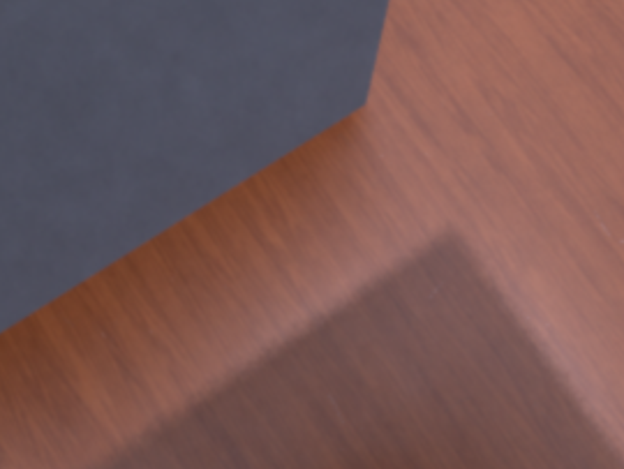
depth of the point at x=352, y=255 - 1023 millimetres
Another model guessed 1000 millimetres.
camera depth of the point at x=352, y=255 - 1023 millimetres
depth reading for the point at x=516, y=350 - 1002 millimetres
